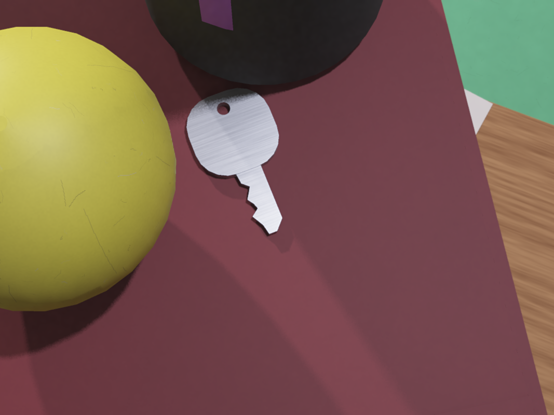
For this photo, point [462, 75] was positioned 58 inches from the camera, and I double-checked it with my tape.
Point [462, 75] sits 58 inches from the camera.
